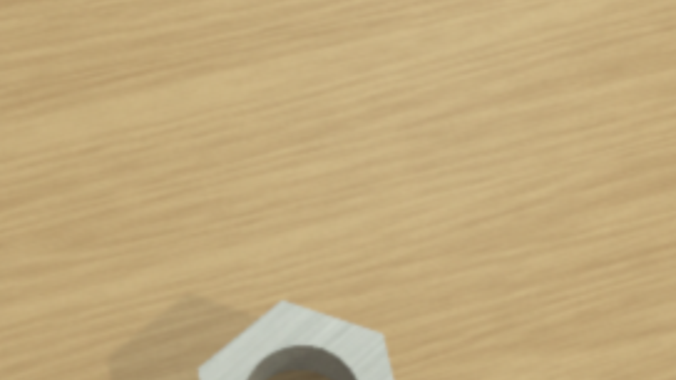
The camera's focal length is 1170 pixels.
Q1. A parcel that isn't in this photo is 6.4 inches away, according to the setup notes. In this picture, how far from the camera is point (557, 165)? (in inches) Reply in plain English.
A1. I'd estimate 11.1 inches.

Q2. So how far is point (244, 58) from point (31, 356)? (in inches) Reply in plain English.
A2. About 3.4 inches apart.

